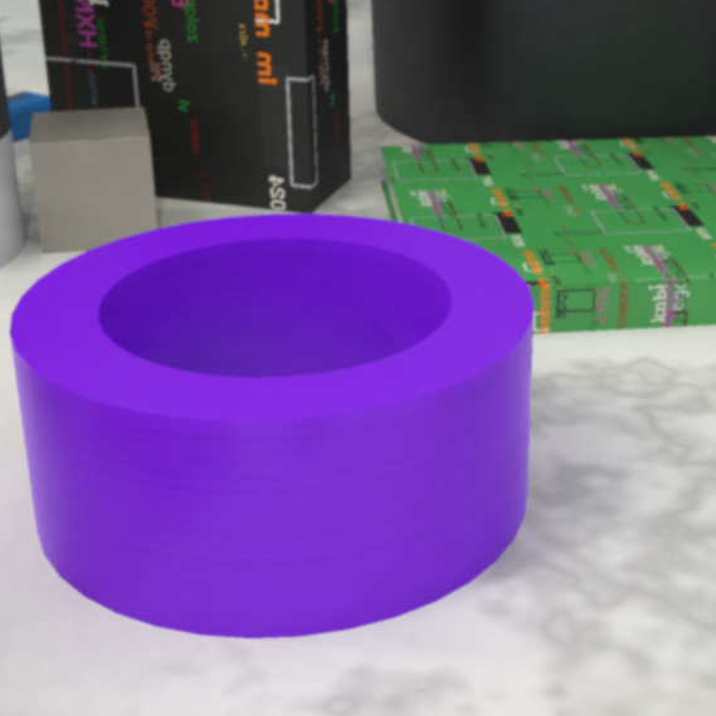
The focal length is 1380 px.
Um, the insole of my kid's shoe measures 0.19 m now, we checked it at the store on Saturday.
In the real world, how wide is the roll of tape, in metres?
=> 0.105
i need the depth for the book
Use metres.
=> 0.444
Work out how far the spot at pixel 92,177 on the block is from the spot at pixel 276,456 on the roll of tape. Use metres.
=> 0.225
